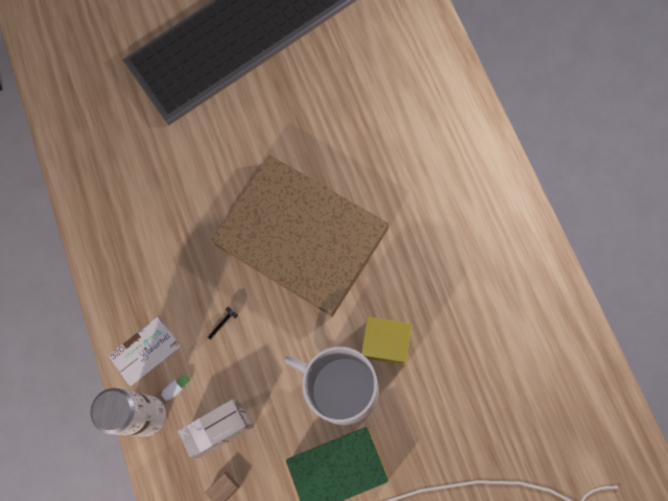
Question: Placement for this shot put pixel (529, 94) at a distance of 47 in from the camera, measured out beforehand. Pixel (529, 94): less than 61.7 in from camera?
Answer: Yes

